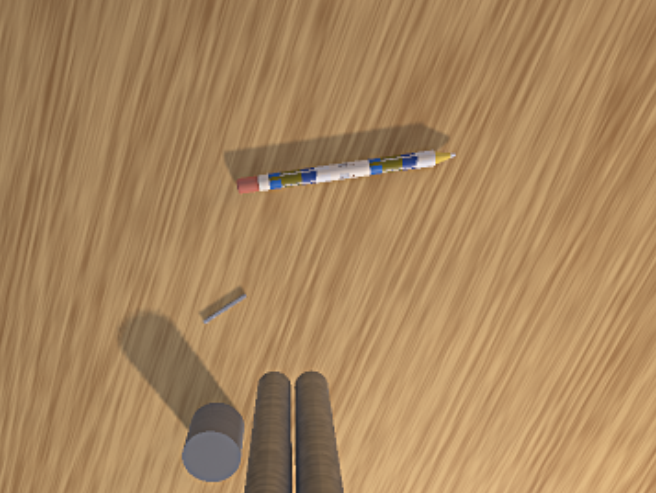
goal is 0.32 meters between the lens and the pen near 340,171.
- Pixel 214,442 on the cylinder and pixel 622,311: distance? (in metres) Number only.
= 0.26
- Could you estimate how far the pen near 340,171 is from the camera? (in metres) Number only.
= 0.33
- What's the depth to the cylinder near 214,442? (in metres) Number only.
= 0.33
